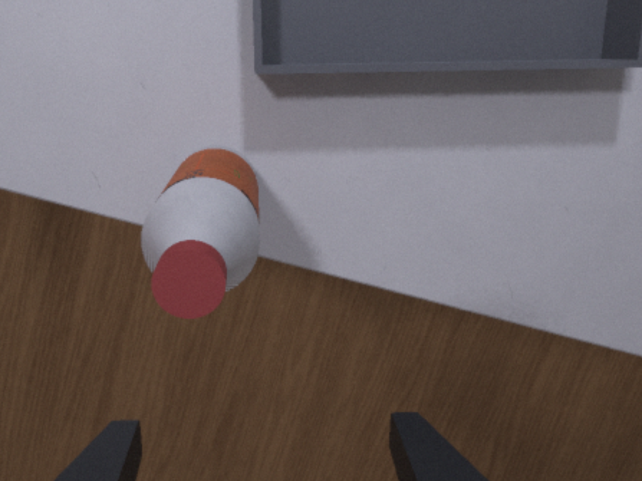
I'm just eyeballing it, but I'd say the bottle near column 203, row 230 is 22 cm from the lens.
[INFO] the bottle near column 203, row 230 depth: 25.7 cm
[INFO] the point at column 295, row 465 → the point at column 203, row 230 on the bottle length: 130.6 cm
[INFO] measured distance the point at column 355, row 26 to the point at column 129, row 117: 16.3 cm
